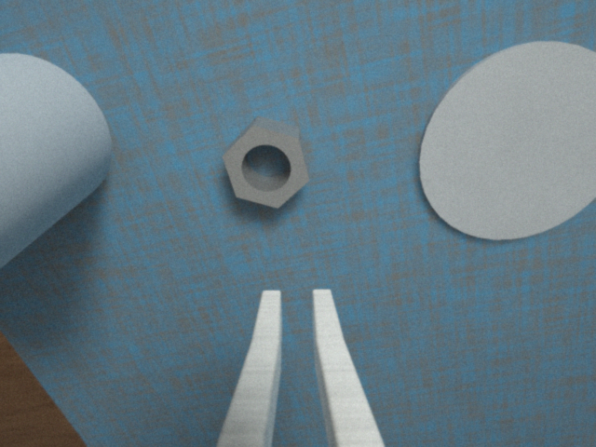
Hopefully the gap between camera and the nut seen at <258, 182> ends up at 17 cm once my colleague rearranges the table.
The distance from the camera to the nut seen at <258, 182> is 21 cm.
